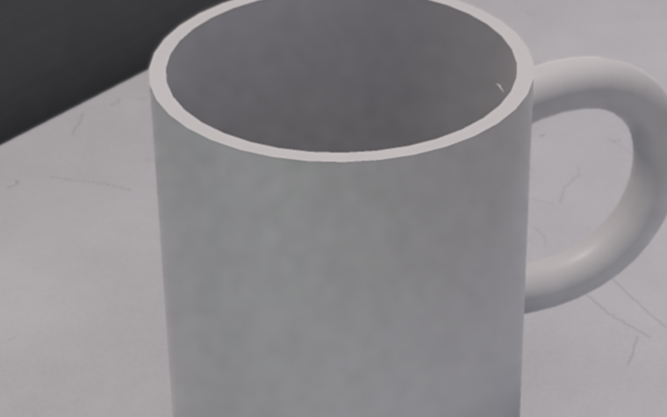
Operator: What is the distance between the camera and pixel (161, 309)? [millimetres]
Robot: 447
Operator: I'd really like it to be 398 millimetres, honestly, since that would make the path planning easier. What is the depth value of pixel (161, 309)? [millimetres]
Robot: 447
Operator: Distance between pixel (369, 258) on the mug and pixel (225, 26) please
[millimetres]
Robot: 64
